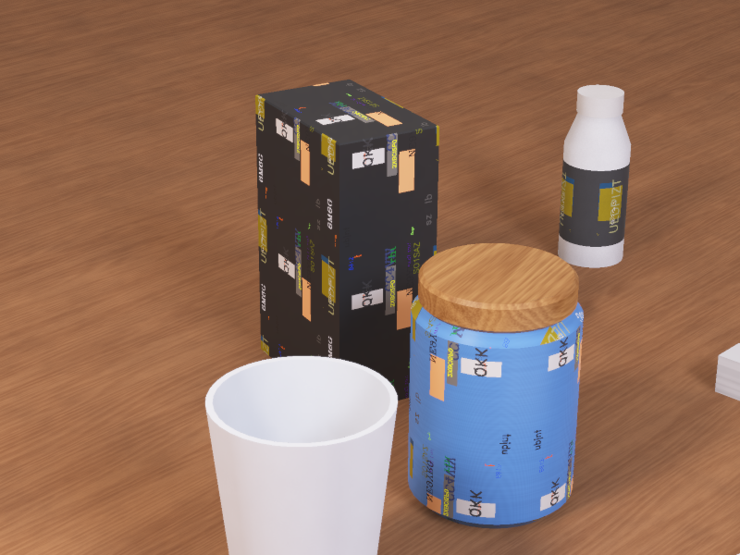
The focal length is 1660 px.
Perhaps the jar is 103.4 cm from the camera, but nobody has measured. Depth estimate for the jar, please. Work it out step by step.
Physical size ≈ 8.1 cm
Endpoints: (410, 383), (578, 388)
Size in pixels = sqrt((578 - 410)^2 + (388 - 383)^2) = 168 px
Distance from the camera = focal length * physical size / size in pixels = 1660 * 8.1 / 168 = 80.0 cm
